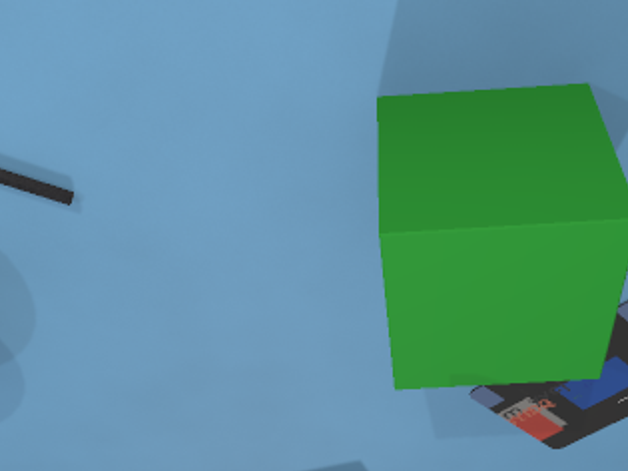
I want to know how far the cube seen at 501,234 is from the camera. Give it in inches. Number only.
5.2
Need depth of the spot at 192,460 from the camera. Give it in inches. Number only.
11
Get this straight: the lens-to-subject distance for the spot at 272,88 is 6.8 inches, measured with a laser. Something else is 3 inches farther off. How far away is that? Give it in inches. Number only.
9.8
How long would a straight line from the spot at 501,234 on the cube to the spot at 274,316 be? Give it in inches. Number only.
4.1
